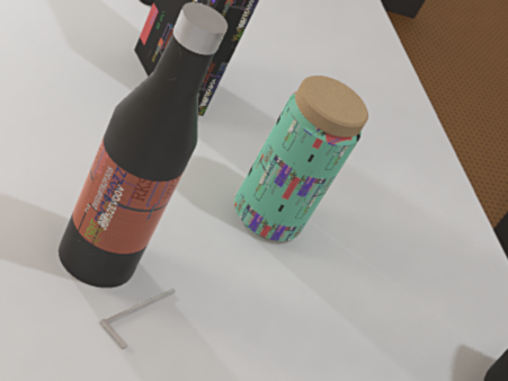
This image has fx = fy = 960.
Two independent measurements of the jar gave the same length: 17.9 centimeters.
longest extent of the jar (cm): 17.9
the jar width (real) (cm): 7.8
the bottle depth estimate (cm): 76.4
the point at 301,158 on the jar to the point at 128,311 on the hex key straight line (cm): 22.6
